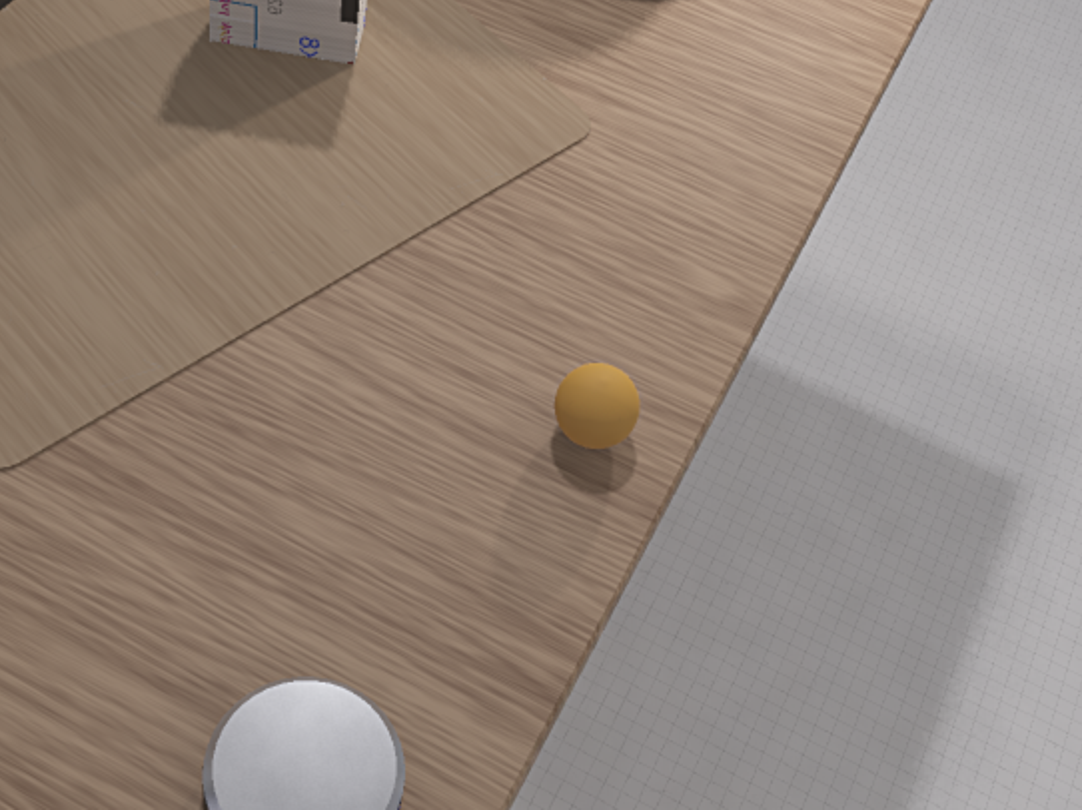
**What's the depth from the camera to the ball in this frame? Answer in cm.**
85.6

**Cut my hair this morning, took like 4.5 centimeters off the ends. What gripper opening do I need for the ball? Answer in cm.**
4.2

